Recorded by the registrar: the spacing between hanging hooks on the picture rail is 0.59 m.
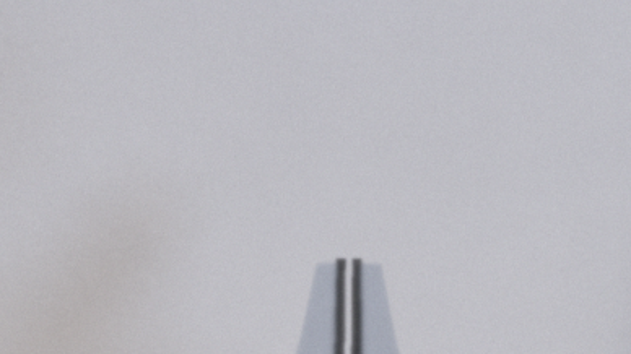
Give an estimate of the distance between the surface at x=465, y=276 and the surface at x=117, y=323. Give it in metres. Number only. 0.092
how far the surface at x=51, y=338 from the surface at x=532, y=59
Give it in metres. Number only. 0.145
